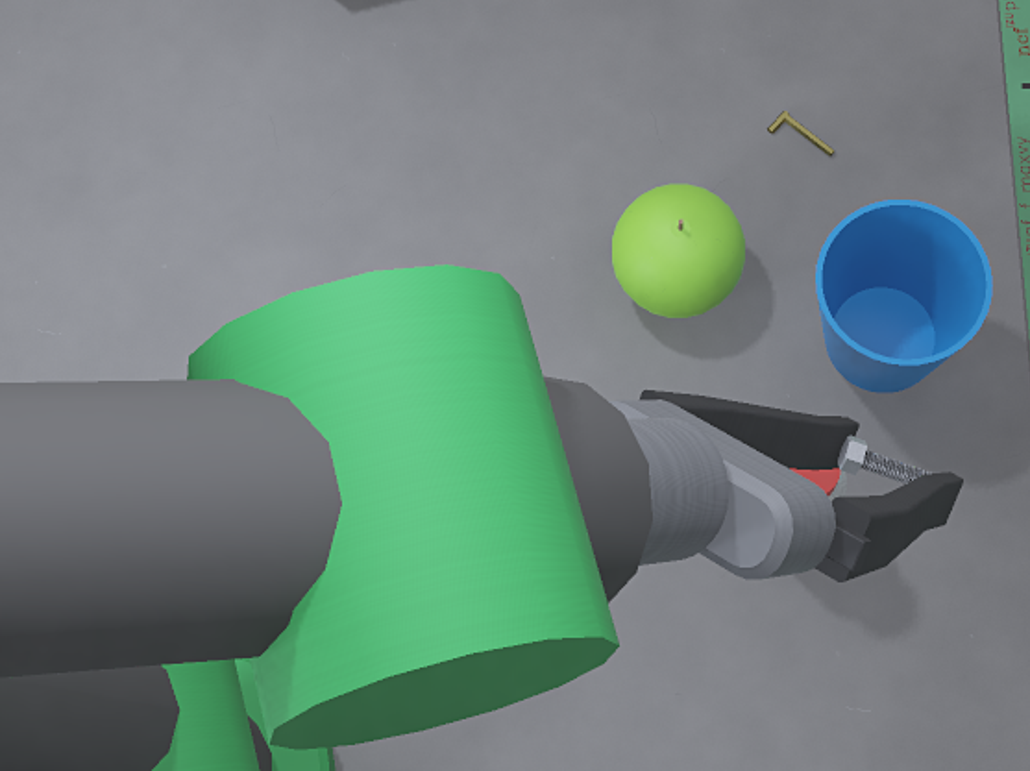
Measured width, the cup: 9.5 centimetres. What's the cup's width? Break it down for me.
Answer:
Actual span ≈ 9.5 cm (as stated)
So the width is 9.5 cm.
